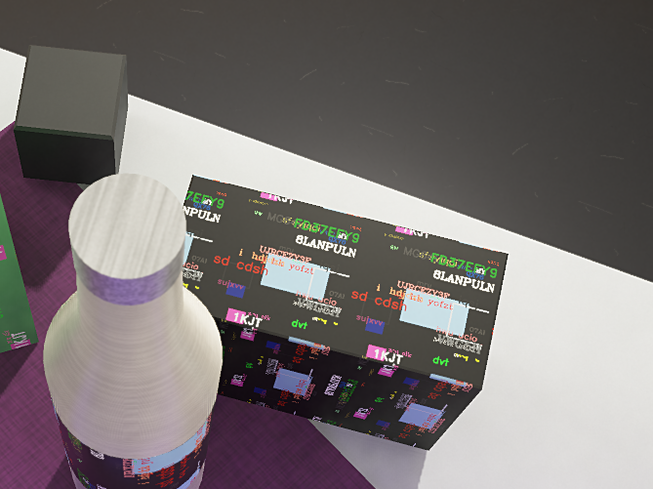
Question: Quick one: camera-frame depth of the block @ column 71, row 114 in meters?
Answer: 0.507m

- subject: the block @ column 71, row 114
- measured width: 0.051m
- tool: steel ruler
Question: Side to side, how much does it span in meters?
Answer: 0.051m

